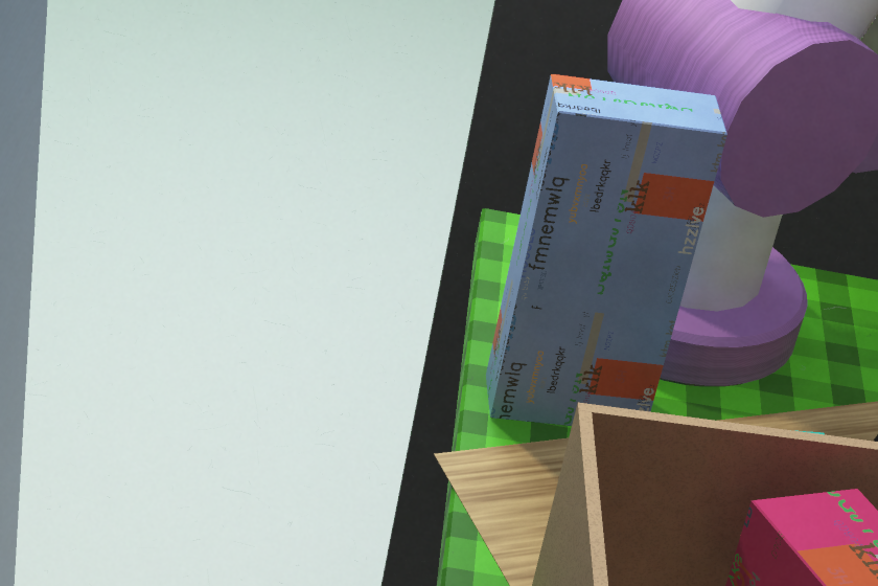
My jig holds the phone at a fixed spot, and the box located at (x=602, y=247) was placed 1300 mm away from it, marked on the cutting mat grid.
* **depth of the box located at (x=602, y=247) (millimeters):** 1300
